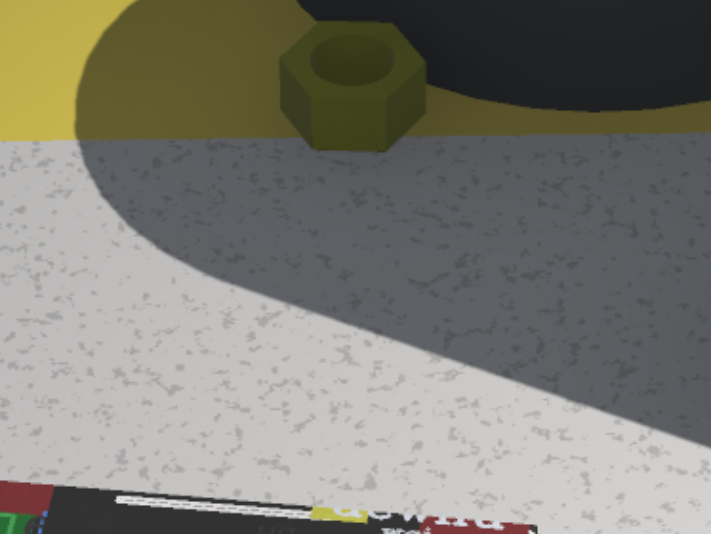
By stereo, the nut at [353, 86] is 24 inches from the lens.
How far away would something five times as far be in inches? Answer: 120 inches
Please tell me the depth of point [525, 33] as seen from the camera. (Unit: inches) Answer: 24.1 inches
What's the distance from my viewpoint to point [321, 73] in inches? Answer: 24.4 inches
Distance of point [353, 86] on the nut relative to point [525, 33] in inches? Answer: 1 inch
